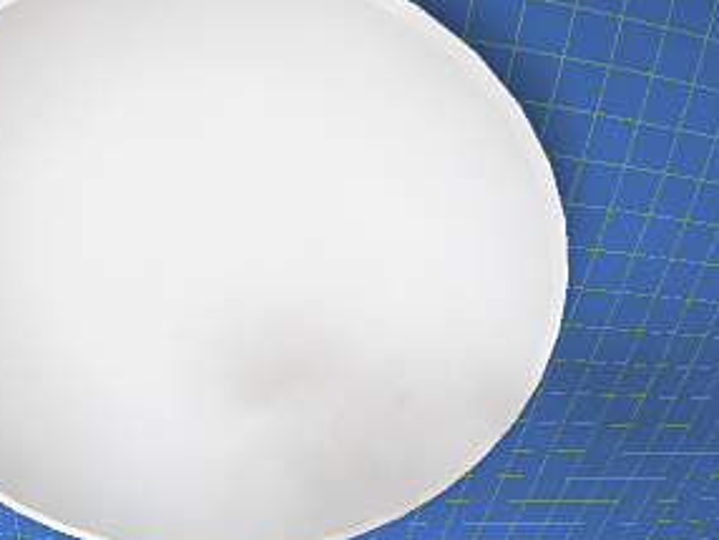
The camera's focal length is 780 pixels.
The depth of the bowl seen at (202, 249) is 6.5 in.
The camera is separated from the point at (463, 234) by 6.3 in.
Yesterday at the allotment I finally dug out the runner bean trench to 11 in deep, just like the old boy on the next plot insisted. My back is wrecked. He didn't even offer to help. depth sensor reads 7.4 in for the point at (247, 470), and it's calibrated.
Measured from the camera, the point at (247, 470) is 7.4 in away.
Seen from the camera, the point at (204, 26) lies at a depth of 5.2 in.
